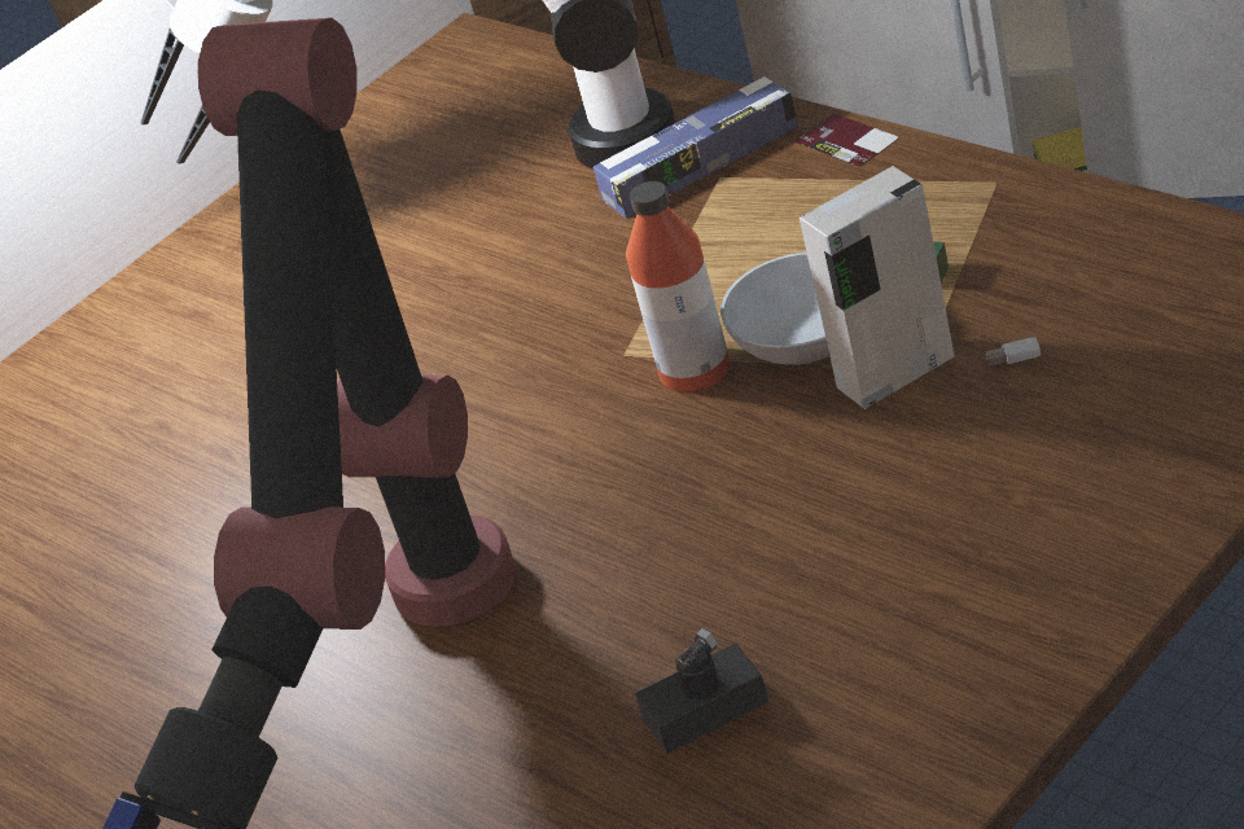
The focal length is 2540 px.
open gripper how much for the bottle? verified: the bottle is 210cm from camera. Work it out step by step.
Depth = 210.0 cm (from the question)
Opposite edges: (636, 295), (707, 276)
Size in the image = sqrt((707 - 636)^2 + (295 - 276)^2) = 73 px
Actual size = depth * size in the image / focal length = 210.0 * 73 / 2540 = 6.0 cm
